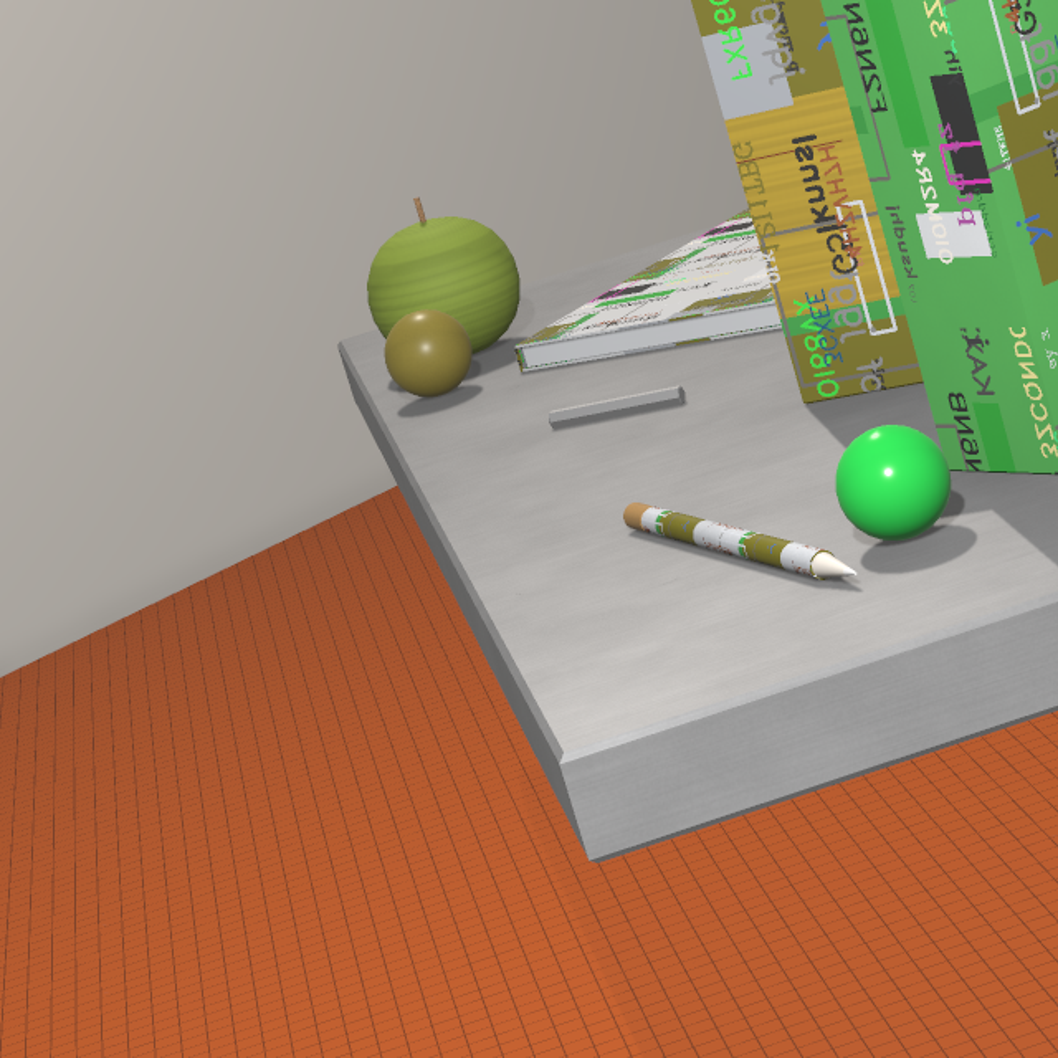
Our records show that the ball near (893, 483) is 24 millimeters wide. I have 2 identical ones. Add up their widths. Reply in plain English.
That would be 48 millimeters.
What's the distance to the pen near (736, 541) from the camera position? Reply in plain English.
The depth is 757 millimeters.
